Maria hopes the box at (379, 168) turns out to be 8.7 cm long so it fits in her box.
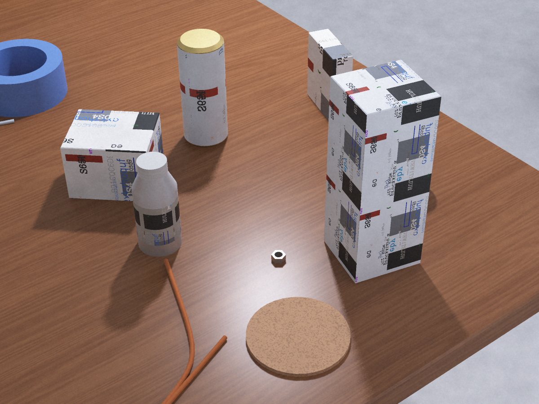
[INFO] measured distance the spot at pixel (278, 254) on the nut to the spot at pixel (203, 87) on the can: 22.5 cm
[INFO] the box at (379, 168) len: 21.3 cm
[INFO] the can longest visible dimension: 14 cm
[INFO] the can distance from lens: 105.1 cm
